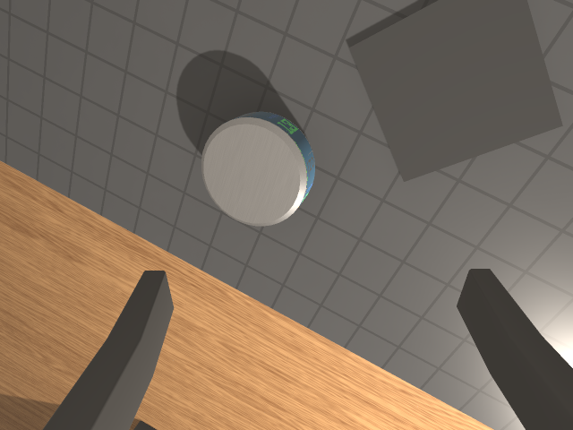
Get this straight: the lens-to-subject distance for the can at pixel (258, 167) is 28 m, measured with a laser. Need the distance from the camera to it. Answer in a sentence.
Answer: It looks closer to 28.4 cm, so I'd double-check that 28 m.
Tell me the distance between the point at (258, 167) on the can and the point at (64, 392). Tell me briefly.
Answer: Roughly 191.8 cm in a straight line.
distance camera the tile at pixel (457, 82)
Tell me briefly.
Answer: Approximately 25.3 cm.
